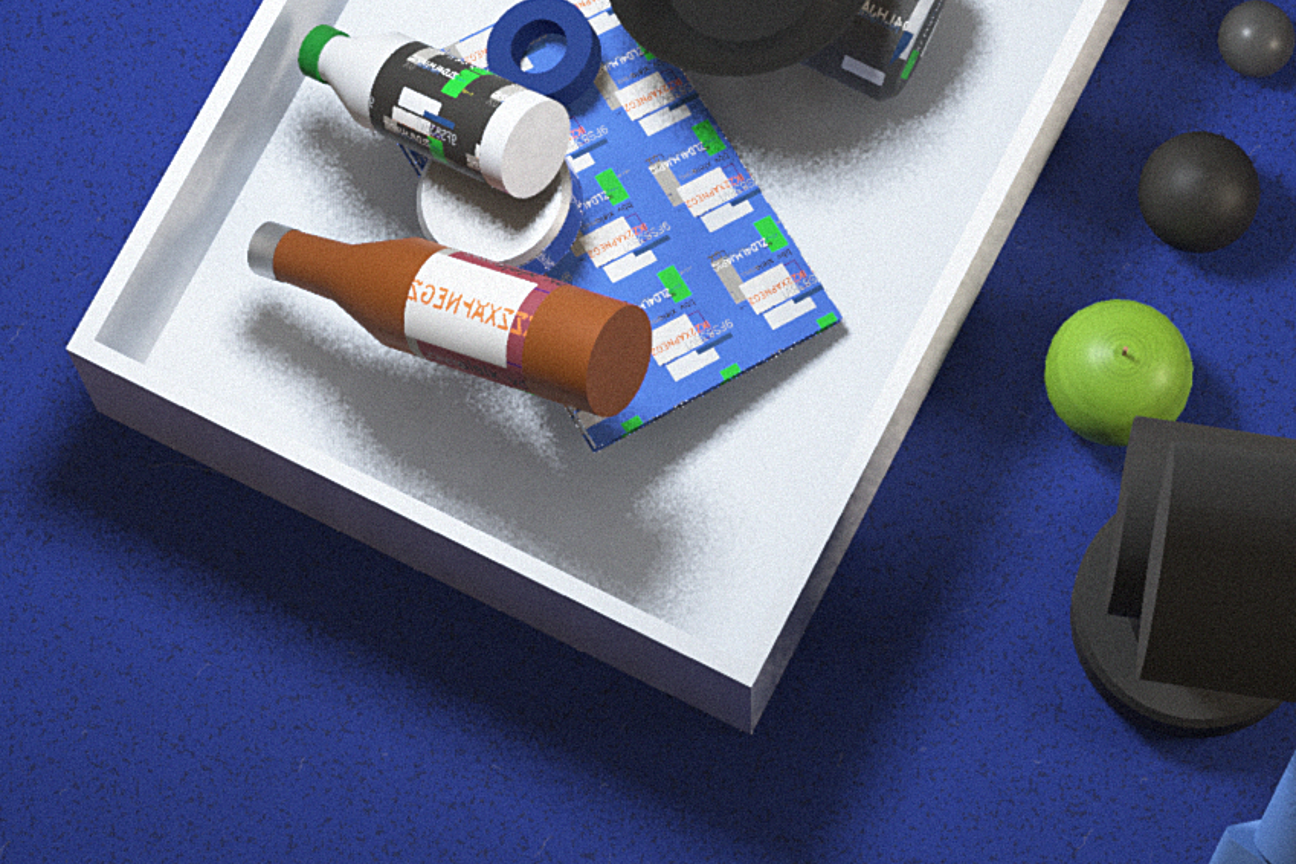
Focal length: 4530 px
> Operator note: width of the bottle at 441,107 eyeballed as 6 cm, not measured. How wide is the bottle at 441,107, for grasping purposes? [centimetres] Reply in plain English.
The span of the bottle at 441,107 from edge to edge is 5 cm.
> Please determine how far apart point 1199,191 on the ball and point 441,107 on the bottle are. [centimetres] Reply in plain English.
The straight-line distance between point 1199,191 on the ball and point 441,107 on the bottle is 41 cm.
